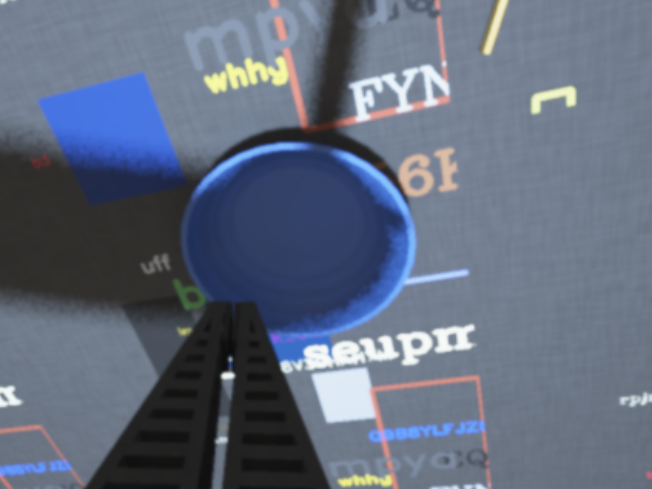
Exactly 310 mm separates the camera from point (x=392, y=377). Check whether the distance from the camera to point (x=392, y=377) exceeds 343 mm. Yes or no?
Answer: No
